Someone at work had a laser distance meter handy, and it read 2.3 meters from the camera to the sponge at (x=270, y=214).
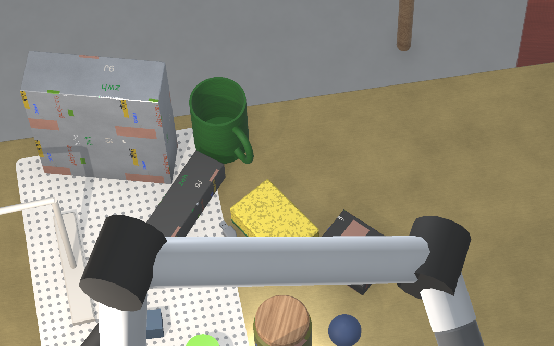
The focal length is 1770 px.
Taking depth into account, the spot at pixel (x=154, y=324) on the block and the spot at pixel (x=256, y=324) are 0.16 meters apart.
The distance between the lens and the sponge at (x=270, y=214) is 2.3 meters.
